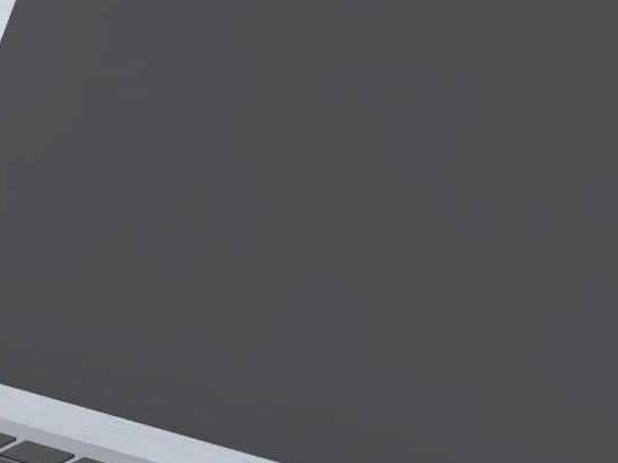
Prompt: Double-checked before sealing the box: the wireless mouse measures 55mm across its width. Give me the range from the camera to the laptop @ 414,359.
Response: about 825mm

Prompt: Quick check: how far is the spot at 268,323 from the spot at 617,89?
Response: about 121mm

